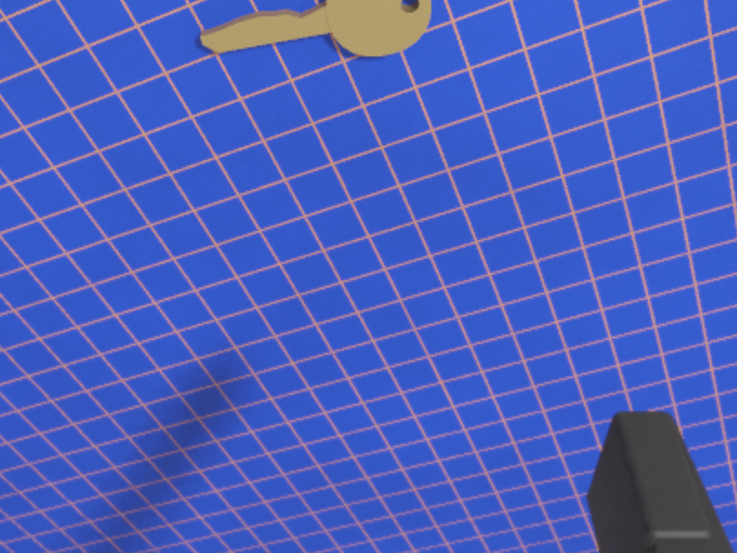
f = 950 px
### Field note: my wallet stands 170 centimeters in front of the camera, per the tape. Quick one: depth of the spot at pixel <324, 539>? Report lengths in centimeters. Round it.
Approximately 36 centimeters

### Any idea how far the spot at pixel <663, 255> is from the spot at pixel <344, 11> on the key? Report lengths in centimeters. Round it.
Approximately 11 centimeters

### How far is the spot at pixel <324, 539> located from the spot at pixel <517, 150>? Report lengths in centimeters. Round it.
Approximately 18 centimeters

